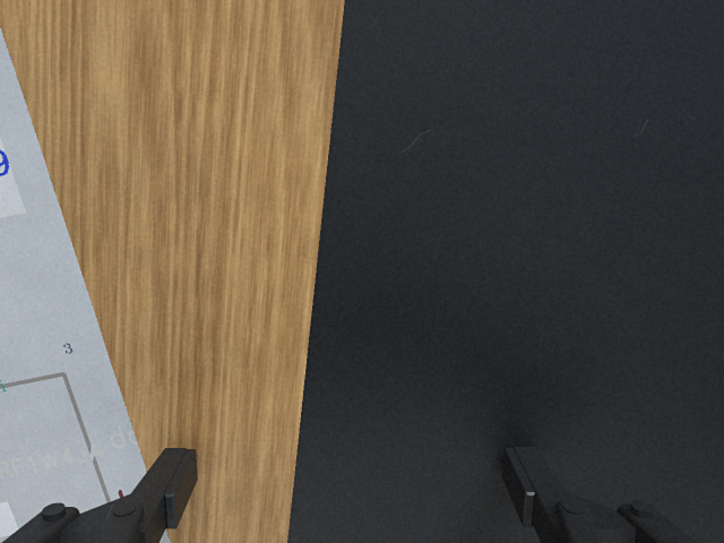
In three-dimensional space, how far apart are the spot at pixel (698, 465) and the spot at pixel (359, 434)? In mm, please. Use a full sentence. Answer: Measured in 3D, the distance from the spot at pixel (698, 465) to the spot at pixel (359, 434) is 93 mm.
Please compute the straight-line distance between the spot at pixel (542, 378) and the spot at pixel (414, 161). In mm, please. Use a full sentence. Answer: A straight line from the spot at pixel (542, 378) to the spot at pixel (414, 161) would be 66 mm long.
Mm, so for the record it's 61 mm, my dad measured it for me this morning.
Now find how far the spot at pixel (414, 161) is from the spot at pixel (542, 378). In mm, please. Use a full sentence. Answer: The 3D distance between the spot at pixel (542, 378) and the spot at pixel (414, 161) comes to 61 mm.
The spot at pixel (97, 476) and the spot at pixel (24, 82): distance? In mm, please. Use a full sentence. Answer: As the crow flies, the spot at pixel (97, 476) to the spot at pixel (24, 82) is 94 mm.
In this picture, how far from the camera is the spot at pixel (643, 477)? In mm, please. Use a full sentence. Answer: The scene depth at the spot at pixel (643, 477) is 157 mm.
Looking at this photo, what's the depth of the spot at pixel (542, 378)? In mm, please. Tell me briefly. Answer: The depth of the spot at pixel (542, 378) is 150 mm.
